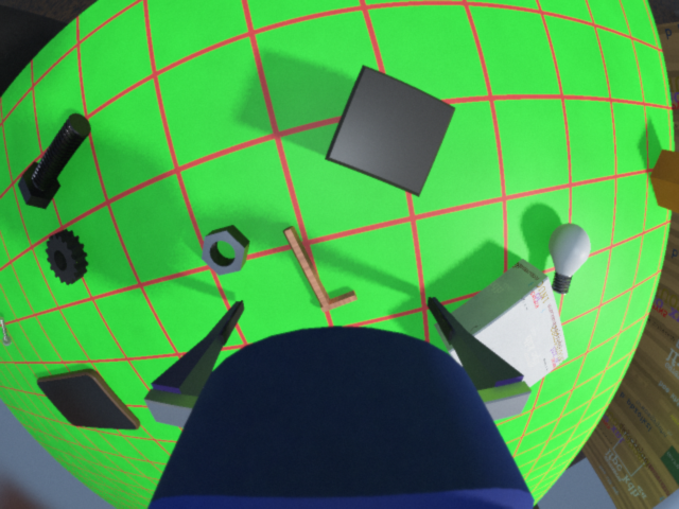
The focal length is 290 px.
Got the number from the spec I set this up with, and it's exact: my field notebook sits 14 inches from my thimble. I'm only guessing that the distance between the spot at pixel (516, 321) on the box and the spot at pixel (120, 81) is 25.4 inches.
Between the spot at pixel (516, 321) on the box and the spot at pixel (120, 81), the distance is 9.1 inches.
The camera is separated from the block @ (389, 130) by 3.3 inches.
